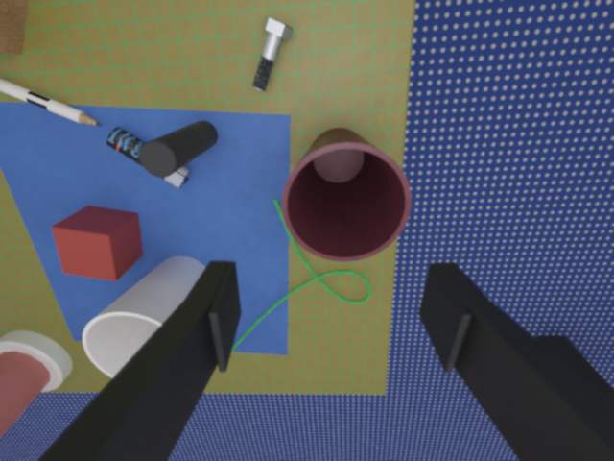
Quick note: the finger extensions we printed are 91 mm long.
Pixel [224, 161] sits 270 mm from the camera.
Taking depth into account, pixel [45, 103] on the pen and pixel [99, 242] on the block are 117 mm apart.
